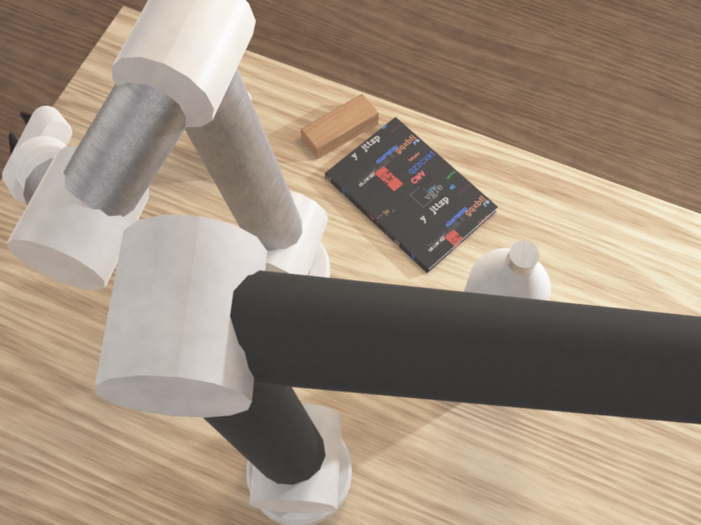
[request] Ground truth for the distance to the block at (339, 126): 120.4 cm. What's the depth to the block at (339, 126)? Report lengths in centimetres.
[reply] 120.4 cm
